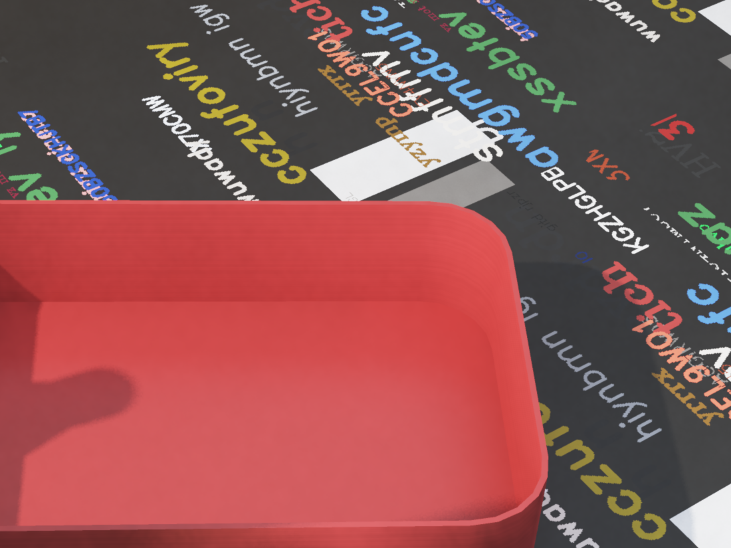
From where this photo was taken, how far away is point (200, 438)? Approx. 867mm
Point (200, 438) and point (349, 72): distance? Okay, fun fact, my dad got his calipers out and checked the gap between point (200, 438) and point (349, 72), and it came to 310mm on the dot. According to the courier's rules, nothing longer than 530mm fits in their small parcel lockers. 310mm
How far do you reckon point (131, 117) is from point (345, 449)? Approx. 282mm
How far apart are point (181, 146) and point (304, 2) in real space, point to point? Approx. 163mm
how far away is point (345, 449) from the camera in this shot Approx. 877mm
